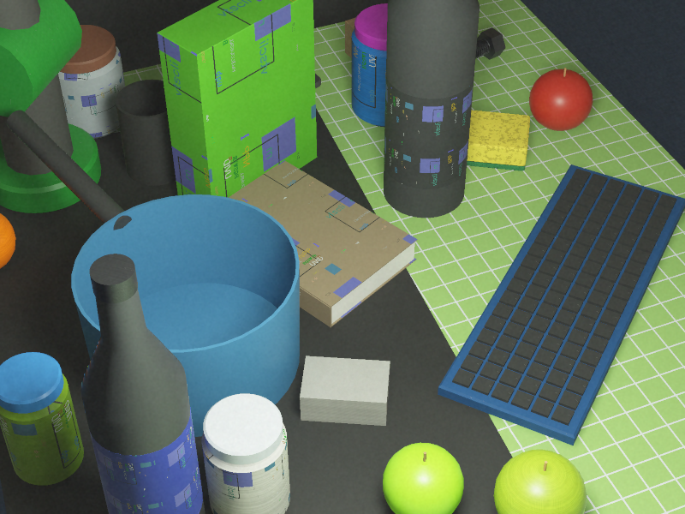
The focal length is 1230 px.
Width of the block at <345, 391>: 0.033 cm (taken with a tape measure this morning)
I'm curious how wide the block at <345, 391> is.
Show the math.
0.033 cm can't be right, so I'll go by the picture.
Depth ≈ 108.6 cm
Edge pixels: (301, 388), (388, 393)
Span in the image = √((388 − 301)² + (393 − 388)²) = 87 px
Real span = depth × span in the image / focal length = 108.6 × 87 / 1230 = 7.7 cm
